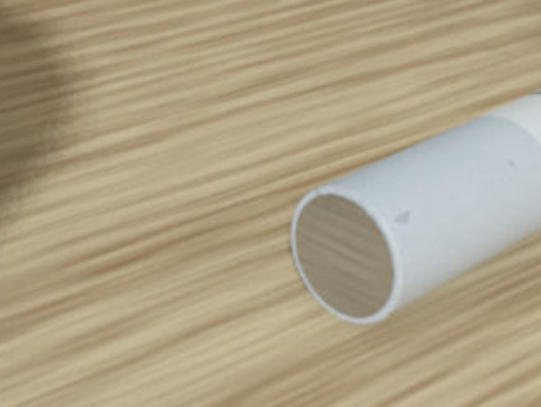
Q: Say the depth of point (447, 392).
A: 175 millimeters
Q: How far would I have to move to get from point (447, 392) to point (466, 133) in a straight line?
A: 45 millimeters
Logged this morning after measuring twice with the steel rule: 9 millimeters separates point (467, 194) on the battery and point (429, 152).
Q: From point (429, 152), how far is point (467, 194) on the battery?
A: 9 millimeters
